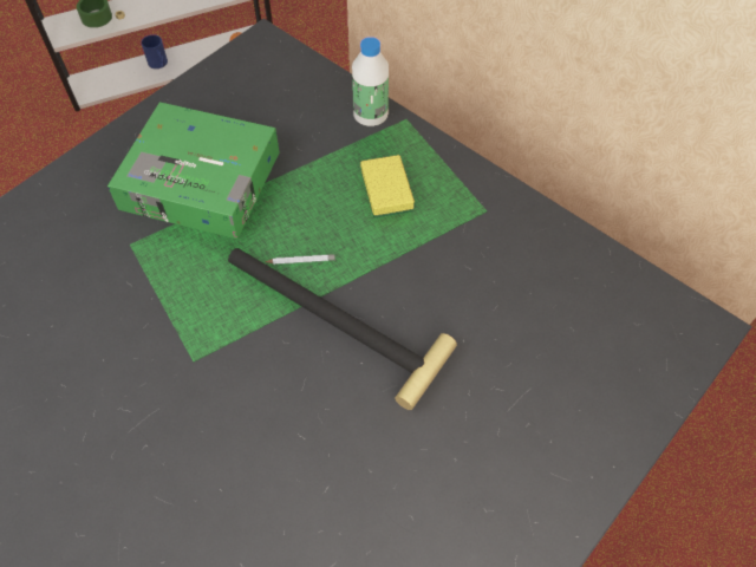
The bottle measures 5.3 cm across.
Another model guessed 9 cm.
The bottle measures 5.3 cm across.
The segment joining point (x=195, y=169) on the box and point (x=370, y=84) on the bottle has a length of 29.7 cm.
